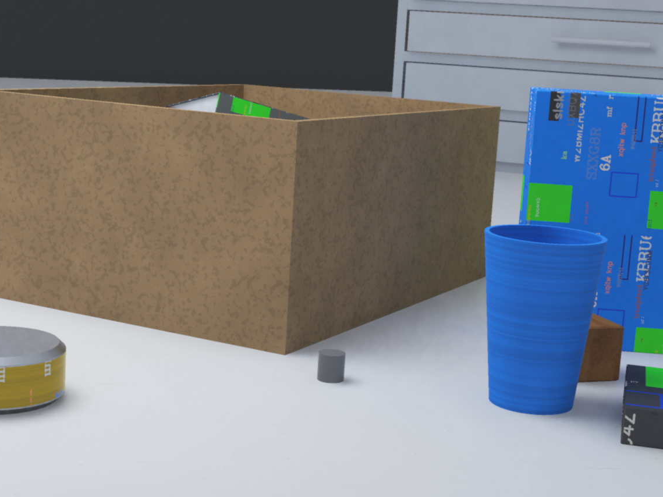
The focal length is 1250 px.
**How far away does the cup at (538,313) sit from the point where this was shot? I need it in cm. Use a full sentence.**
Measured from the camera, the cup at (538,313) is 78.6 centimeters away.

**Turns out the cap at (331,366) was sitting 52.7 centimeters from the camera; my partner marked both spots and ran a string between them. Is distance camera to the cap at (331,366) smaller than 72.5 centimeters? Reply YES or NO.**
YES

